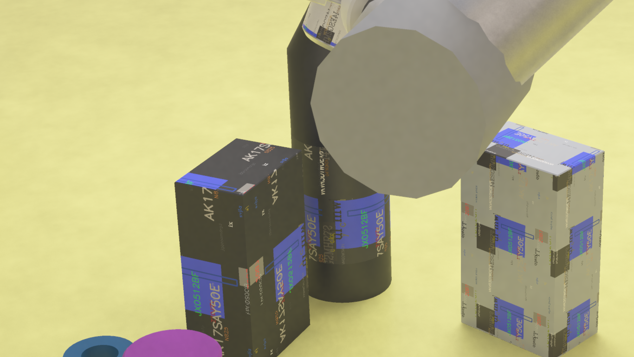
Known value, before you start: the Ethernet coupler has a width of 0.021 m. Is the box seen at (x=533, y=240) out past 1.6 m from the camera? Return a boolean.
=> False
